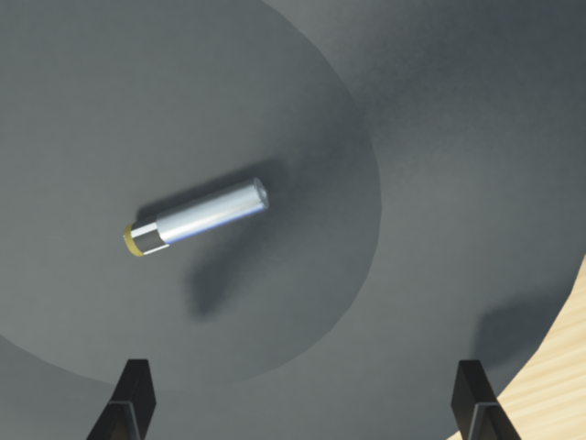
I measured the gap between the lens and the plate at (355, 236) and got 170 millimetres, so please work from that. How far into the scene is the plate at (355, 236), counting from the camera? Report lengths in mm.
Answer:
170 millimetres.
